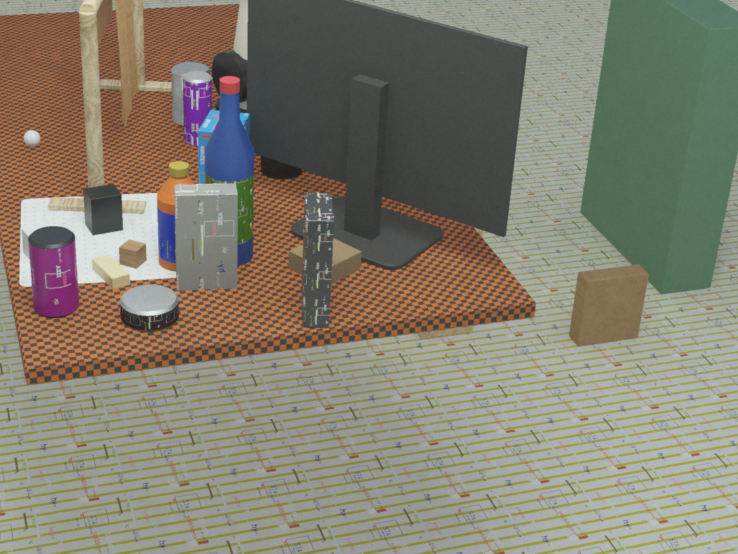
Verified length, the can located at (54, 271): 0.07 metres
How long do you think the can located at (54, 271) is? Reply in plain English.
The stated value is 0.07 metres.
